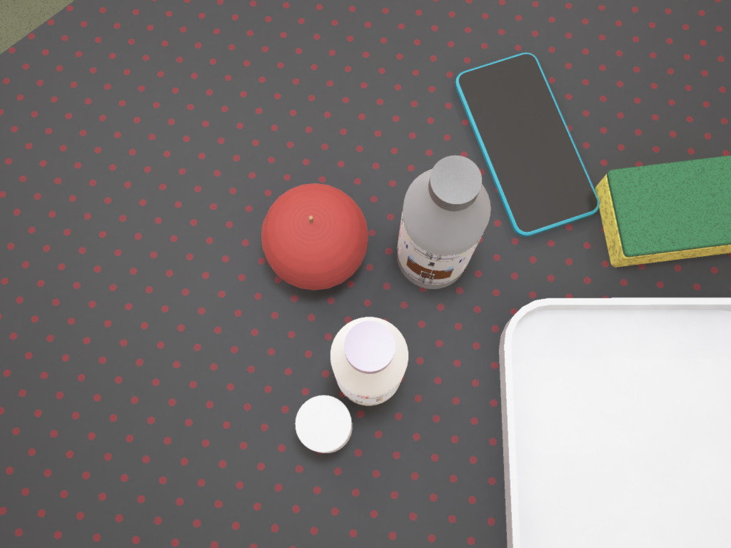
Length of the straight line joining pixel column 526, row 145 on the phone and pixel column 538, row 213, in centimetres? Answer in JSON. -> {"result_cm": 5.8}
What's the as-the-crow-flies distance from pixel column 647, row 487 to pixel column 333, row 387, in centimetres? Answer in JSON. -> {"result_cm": 24}
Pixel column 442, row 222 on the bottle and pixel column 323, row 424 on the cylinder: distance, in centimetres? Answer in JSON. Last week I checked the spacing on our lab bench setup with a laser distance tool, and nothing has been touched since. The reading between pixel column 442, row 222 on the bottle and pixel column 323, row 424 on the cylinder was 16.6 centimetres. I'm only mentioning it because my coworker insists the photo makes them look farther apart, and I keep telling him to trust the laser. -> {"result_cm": 16.6}
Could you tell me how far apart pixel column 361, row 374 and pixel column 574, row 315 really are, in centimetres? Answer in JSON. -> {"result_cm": 20.5}
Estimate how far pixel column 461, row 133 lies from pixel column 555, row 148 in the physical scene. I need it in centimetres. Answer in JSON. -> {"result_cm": 7.6}
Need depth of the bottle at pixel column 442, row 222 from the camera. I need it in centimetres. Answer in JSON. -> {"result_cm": 46.9}
